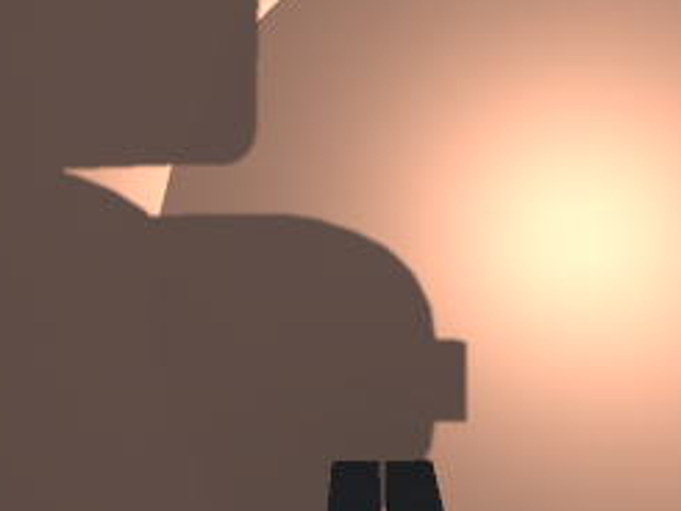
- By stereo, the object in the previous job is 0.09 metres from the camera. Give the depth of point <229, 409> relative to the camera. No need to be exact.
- 0.13 metres
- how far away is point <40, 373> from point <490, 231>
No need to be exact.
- 0.09 metres
